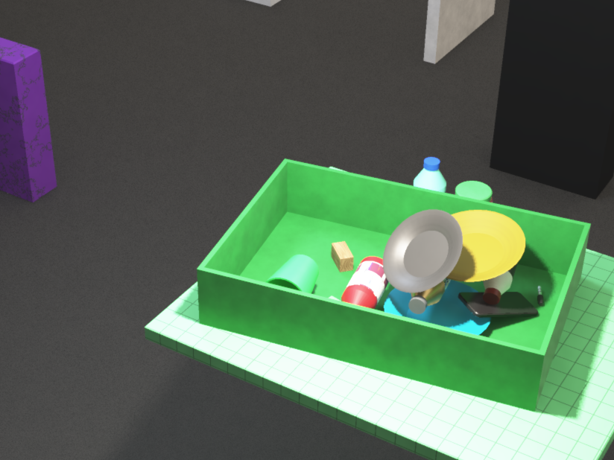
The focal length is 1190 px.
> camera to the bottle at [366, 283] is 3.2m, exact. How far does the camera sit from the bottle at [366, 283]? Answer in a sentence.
Measured from the camera, the bottle at [366, 283] is 3.2m away.
